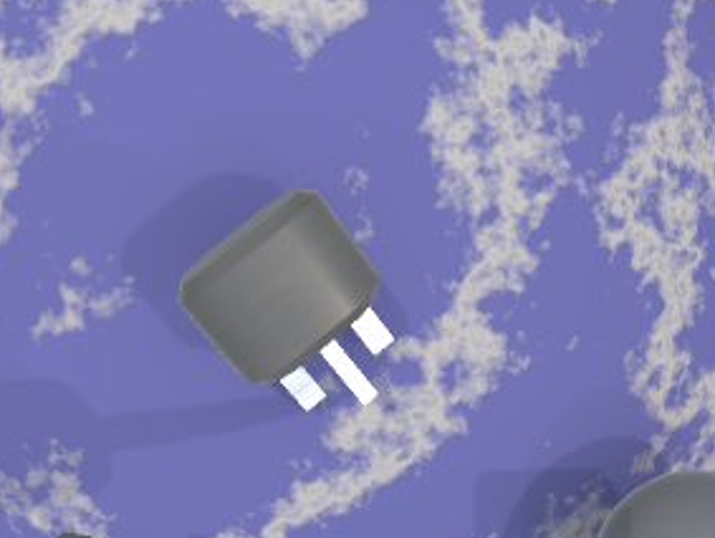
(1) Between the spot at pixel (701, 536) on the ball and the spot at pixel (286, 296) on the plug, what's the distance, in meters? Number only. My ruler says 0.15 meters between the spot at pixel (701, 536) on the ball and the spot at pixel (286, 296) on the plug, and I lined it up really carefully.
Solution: 0.15
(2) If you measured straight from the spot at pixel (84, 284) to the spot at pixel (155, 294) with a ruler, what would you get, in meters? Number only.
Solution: 0.02
